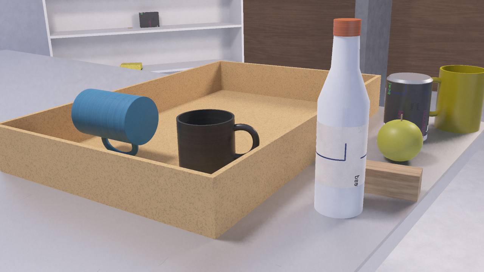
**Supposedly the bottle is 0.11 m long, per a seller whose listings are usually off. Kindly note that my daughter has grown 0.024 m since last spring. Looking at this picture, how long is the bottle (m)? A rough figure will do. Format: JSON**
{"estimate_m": 0.23}

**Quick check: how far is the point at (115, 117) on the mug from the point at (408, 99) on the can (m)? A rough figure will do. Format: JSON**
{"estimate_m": 0.46}

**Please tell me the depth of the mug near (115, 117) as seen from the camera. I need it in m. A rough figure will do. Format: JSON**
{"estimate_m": 0.7}

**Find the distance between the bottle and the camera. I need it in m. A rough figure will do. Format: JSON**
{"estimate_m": 0.55}

